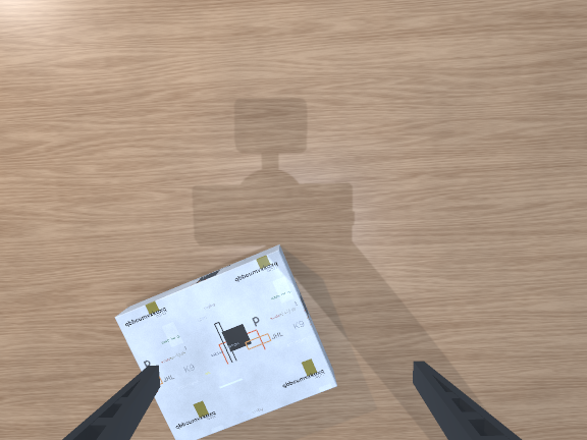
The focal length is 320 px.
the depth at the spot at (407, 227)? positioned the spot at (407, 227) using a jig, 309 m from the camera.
I think there's been a mix-up: it looks like 309 mm, not 309 m.
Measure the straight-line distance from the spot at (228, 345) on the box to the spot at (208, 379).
approx 38 mm
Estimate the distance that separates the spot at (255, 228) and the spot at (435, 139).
I'd say 188 mm.
